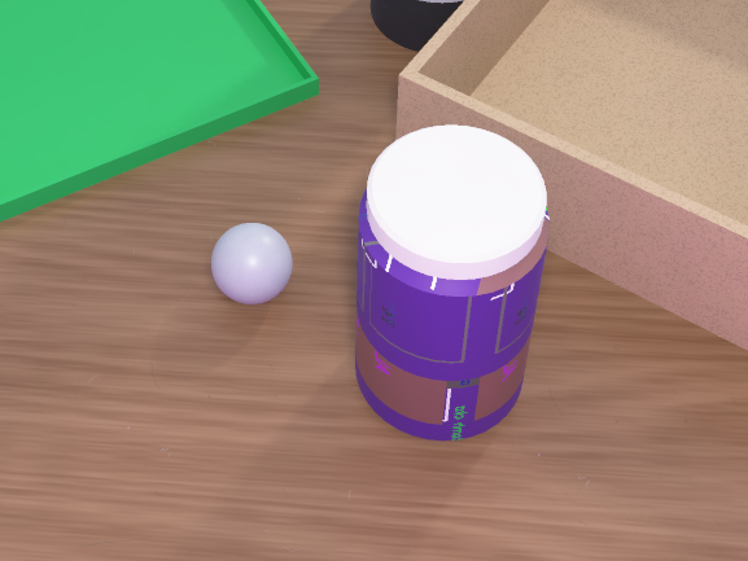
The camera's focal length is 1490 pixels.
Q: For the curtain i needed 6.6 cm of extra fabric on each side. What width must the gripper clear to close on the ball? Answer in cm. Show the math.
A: Distance from the camera: about 71.4 cm
Opposite edges: (211, 263), (292, 263)
Apparent span = 292 - 211 = 81 px
Real span = distance from the camera * apparent span / focal length = 71.4 * 81 / 1490 = 3.9 cm
